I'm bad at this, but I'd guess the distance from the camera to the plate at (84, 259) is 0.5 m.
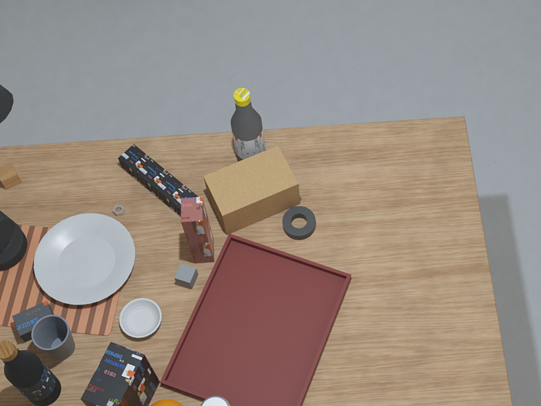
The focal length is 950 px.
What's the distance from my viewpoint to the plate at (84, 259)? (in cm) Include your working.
Actual size ≈ 19.0 cm
Endpoints: (37, 280), (131, 237)
Apparent size = √((131 - 37)² + (280 - 237)²) = 103 px
Distance from the camera = focal length · actual size / apparent size = 950 · 19.0 / 103 = 175.2 cm
